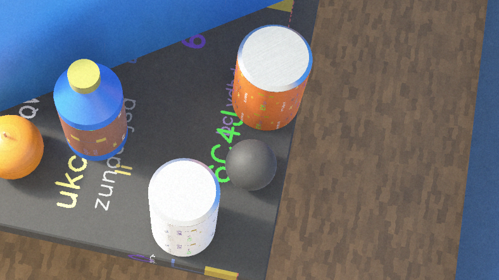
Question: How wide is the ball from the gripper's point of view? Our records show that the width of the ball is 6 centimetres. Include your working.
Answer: True size = 6.0 cm (your figure)
No estimate is needed, so the answer is 6.0 cm.
